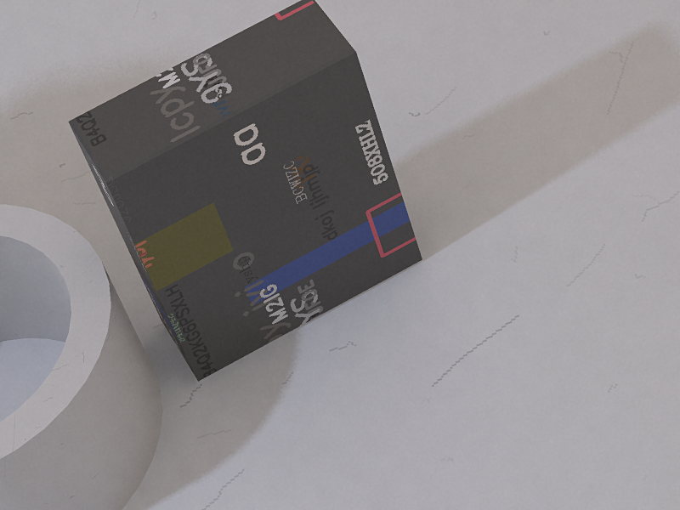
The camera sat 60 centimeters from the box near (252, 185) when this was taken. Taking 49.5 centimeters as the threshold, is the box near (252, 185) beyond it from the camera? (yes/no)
Yes.
